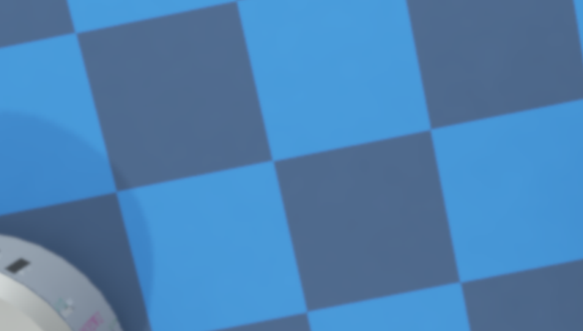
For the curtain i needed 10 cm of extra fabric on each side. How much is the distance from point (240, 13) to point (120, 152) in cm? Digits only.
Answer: 5.3
